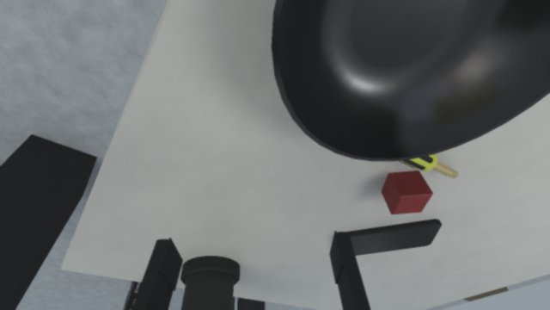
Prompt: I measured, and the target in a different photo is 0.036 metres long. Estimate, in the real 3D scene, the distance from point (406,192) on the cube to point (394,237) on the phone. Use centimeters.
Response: approximately 13.7 centimeters

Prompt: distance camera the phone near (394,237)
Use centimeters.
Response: approximately 34.5 centimeters

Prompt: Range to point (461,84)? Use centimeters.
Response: approximately 17 centimeters

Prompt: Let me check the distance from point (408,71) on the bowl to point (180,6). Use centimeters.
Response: approximately 15.3 centimeters

